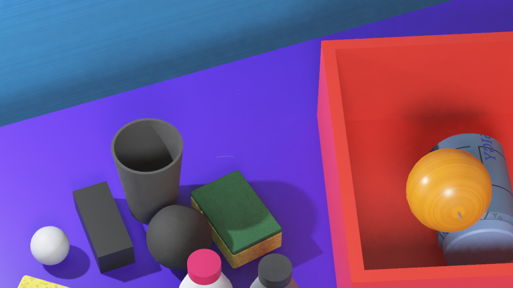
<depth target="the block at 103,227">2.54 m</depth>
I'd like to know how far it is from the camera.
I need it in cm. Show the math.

Depth = 254.0 cm (given)
So the depth is 254.0 cm.
